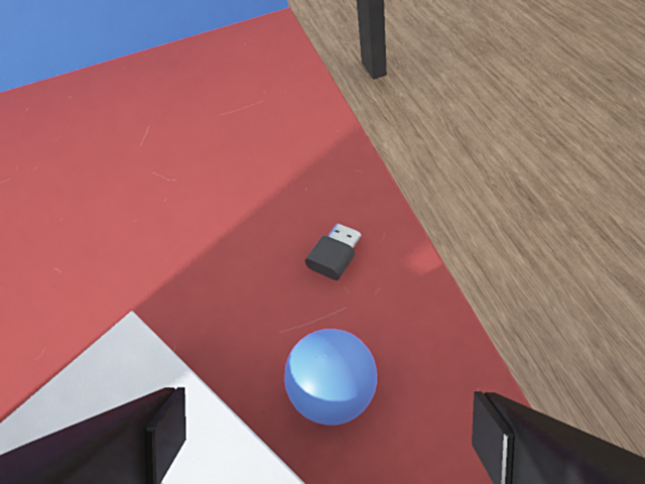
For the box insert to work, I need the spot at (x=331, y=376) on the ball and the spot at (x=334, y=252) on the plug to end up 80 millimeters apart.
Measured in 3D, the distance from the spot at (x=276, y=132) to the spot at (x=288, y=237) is 99 millimeters.
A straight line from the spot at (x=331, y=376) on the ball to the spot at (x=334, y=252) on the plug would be 85 millimeters long.
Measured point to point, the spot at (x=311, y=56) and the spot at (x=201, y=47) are 110 millimeters apart.
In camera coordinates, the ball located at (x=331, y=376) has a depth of 185 millimeters.
